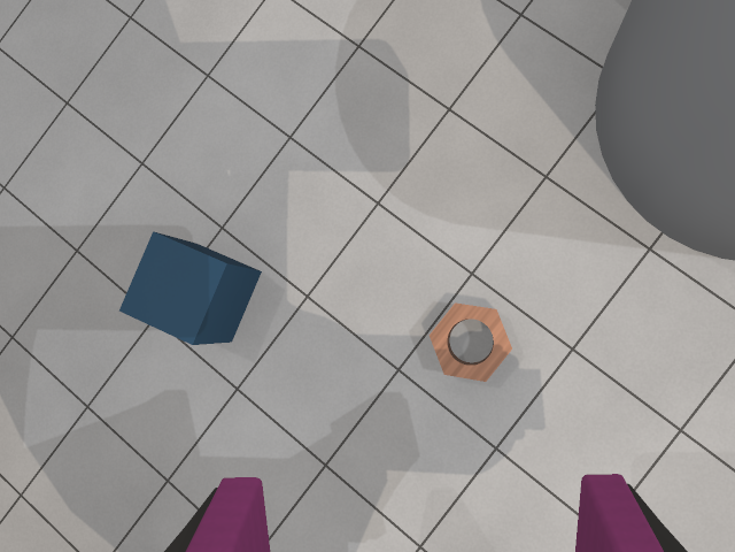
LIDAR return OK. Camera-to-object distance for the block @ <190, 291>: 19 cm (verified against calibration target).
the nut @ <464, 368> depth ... 18.5 cm.
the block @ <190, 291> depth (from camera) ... 19 cm.
